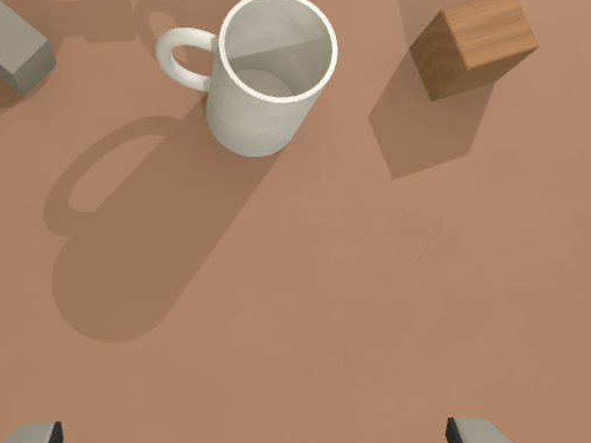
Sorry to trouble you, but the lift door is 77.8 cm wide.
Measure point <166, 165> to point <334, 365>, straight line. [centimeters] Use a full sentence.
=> In the real scene, point <166, 165> and point <334, 365> are separated by 17.3 cm, point to point.
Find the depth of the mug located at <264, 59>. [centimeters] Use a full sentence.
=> The distance from the camera to the mug located at <264, 59> is 45.5 cm.
